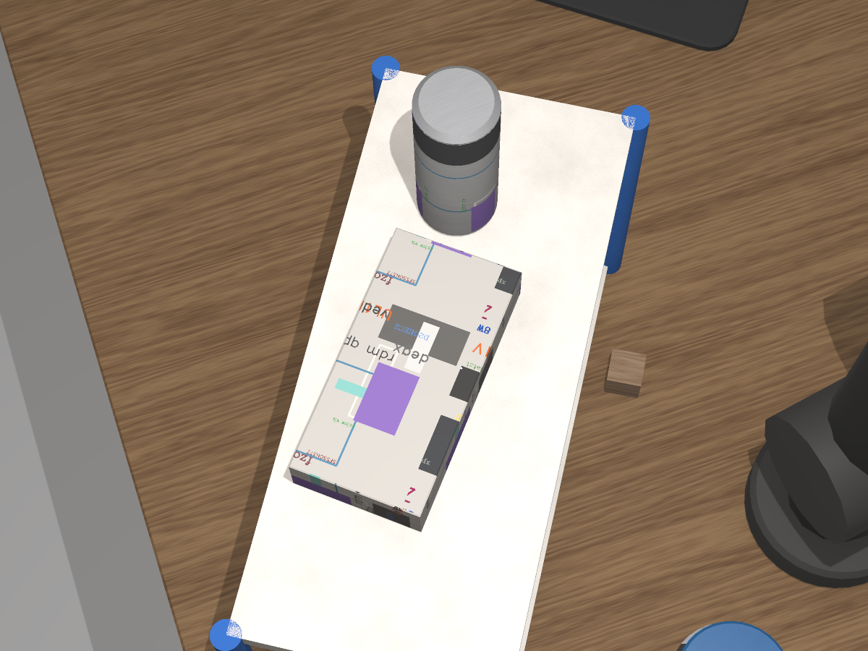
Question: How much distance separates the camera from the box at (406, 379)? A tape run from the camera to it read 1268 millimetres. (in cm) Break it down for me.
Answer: Depth ≈ 126.8 cm (as stated)
There's nothing to calculate: the depth is 126.8 cm.
